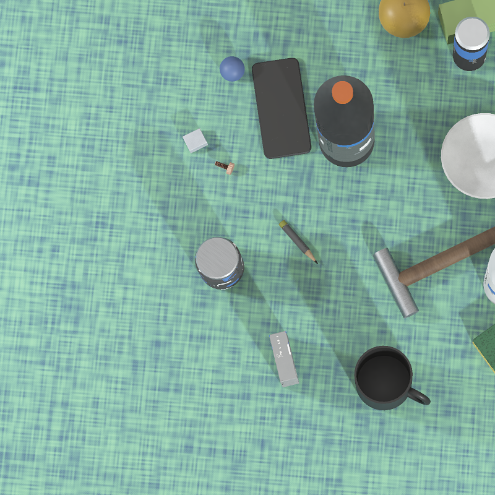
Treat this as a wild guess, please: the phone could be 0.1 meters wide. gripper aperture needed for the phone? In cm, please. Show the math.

Depth ≈ 330.3 cm
Edge pixels: (258, 111), (304, 104)
Size in pixels = √((304 - 258)² + (111 - 104)²) = 47 px
Focal length ≈ 2090 px
Physical size = depth × size in pixels / focal length = 330.3 × 47 / 2090 = 7.4 cm
